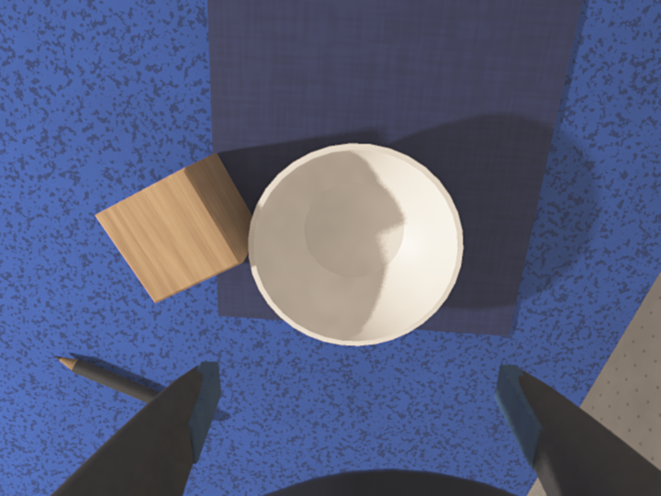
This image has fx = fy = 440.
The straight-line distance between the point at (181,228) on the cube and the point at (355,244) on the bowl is 108 mm.
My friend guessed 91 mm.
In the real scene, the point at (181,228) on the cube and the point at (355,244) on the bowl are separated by 108 mm, point to point.
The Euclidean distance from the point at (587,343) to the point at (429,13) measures 240 mm.
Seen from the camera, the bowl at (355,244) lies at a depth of 283 mm.
